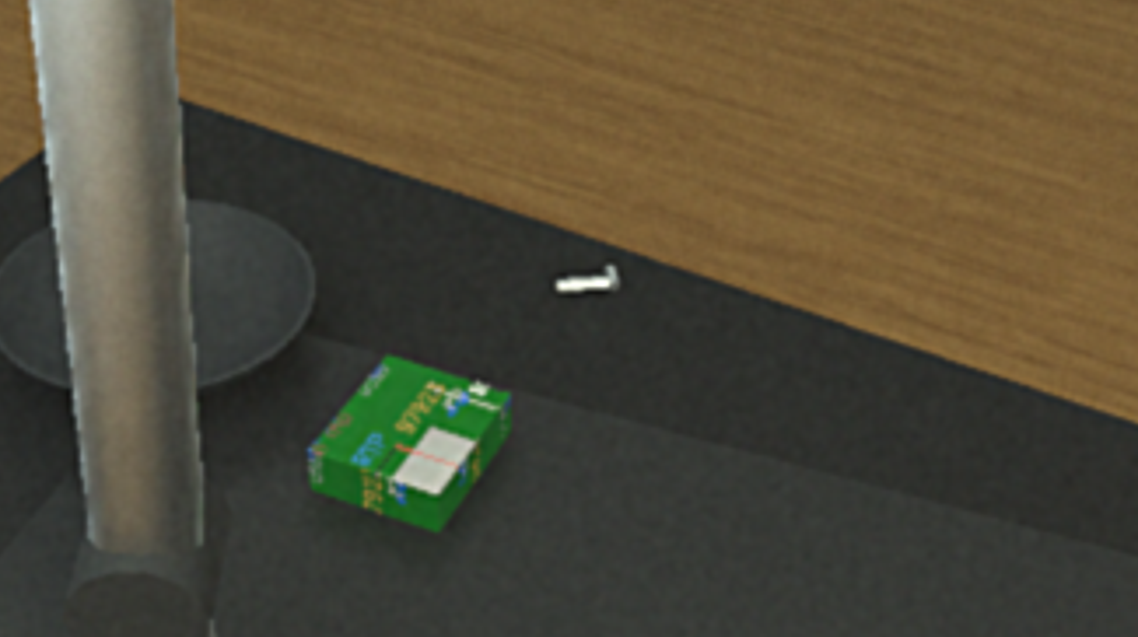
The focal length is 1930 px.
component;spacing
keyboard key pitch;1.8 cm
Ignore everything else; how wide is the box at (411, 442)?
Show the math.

Distance ≈ 95.6 cm
Endpoints: (338, 418), (485, 466)
Span in the image = sqrt((485 - 338)^2 + (466 - 418)^2) = 155 px
Actual span = distance * span in the image / focal length = 95.6 * 155 / 1930 = 7.7 cm
